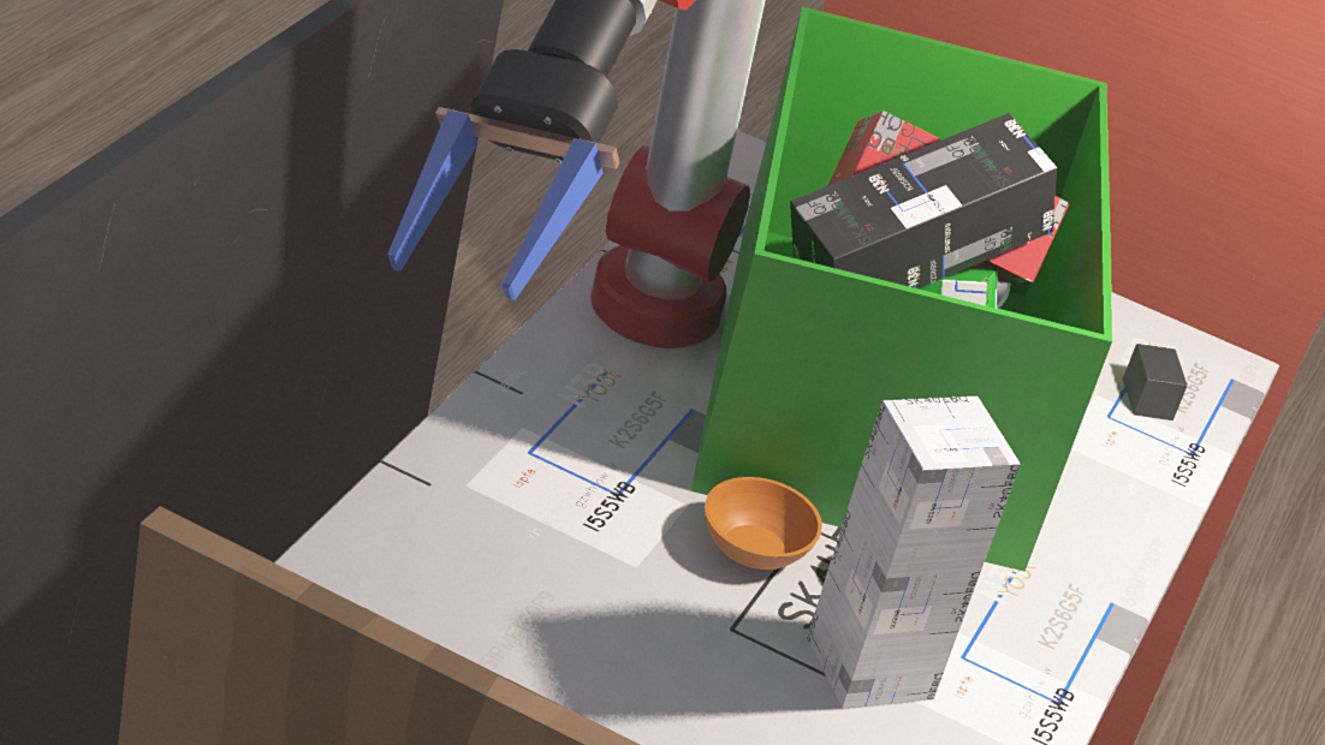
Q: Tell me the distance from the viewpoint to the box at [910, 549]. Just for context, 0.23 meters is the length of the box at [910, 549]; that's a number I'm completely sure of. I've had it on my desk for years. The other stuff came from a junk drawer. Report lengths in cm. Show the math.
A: Actual size ~ 23.0 cm (from the question)
Edge pixels: (864, 706), (962, 397)
Apparent size = sqrt((962 - 864)**2 + (706 - 397)**2) = 324 px
Focal length ~ 2510 px
Depth = focal length * actual size / apparent size = 2510 * 23.0 / 324 = 178.2 cm
